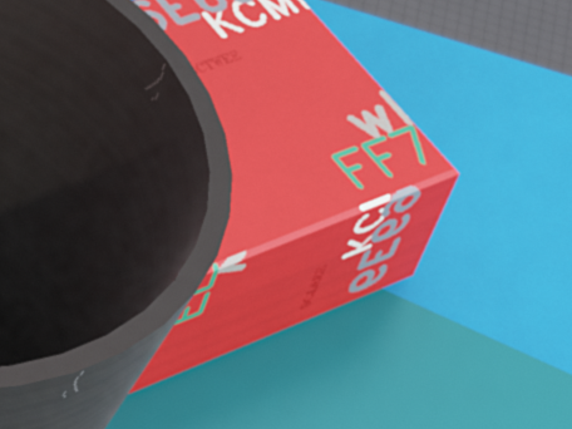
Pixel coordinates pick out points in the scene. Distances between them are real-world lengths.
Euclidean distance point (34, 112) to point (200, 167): 0.037 m
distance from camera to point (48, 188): 0.389 m
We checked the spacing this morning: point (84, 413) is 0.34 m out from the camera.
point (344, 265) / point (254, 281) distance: 0.021 m
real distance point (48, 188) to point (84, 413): 0.055 m
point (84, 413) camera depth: 0.34 m
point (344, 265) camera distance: 0.442 m
